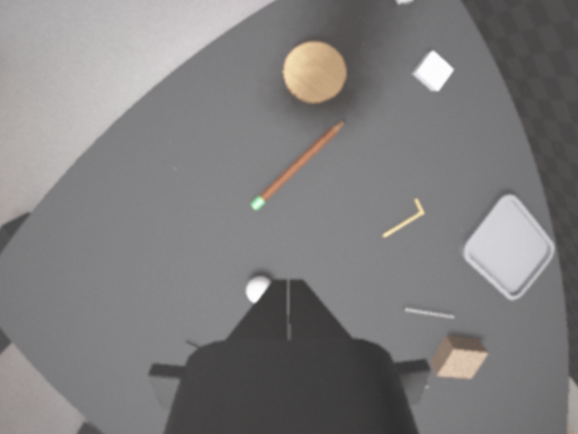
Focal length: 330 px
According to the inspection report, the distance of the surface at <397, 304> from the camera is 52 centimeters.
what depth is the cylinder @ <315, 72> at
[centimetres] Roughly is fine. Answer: 36 centimeters
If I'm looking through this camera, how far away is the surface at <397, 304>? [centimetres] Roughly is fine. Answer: 52 centimeters
